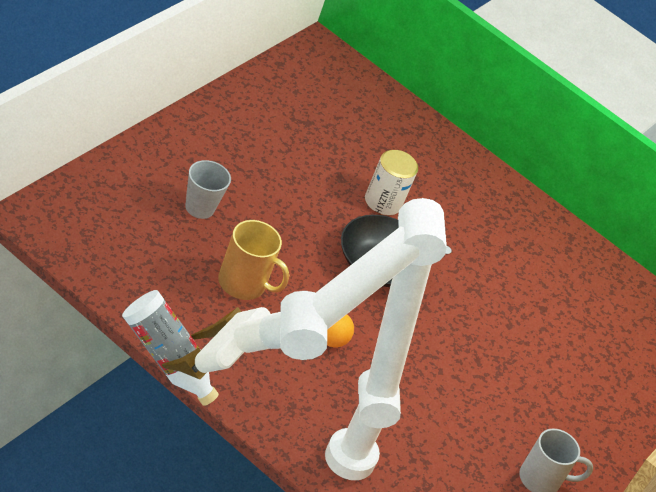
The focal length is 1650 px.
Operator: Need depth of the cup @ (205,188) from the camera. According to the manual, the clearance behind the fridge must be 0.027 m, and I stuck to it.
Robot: 3.01 m.
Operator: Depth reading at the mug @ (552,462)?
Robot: 2.71 m.
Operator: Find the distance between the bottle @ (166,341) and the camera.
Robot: 2.47 m.
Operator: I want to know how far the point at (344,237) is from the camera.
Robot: 3.01 m.
